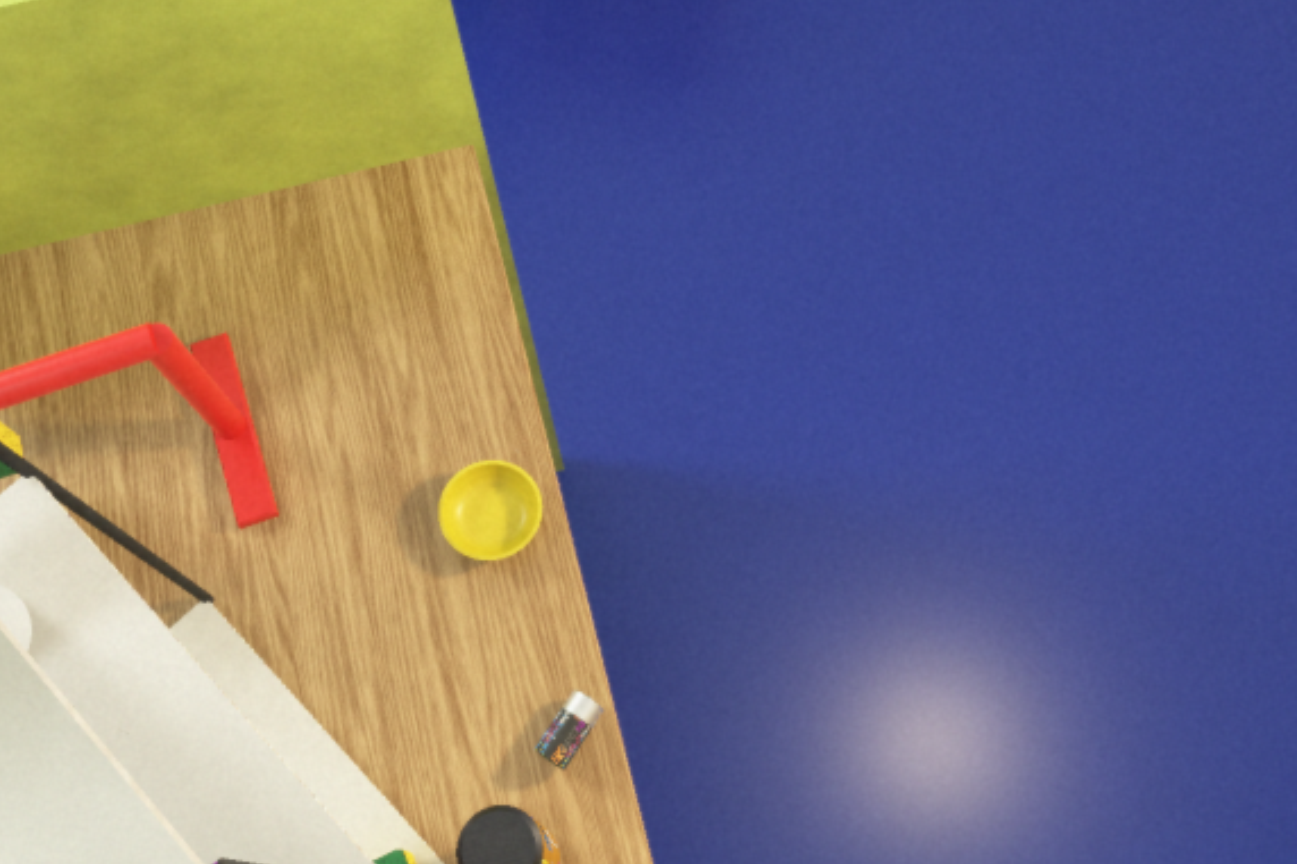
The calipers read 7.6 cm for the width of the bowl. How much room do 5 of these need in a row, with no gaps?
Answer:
38 cm.
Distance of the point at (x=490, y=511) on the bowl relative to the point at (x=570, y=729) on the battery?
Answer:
Around 17.7 cm.
